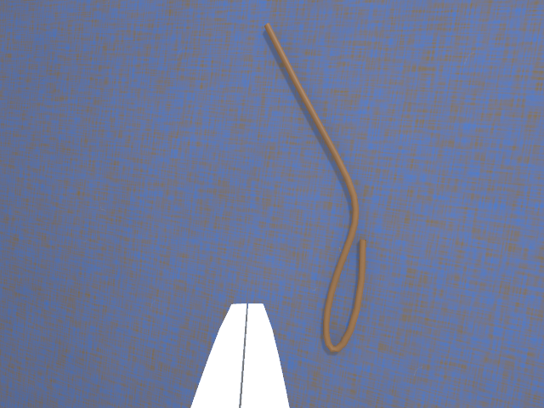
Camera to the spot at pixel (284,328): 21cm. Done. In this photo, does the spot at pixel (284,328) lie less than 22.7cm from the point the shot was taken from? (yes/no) Yes
